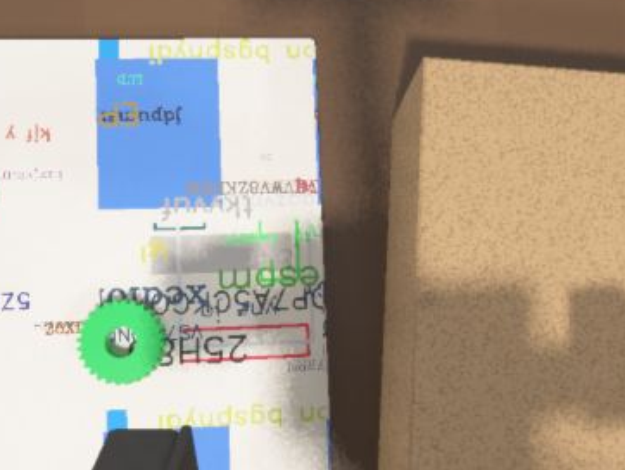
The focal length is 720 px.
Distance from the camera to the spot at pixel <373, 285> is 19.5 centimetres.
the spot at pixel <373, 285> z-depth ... 19.5 centimetres
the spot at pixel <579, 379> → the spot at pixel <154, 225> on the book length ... 10.9 centimetres
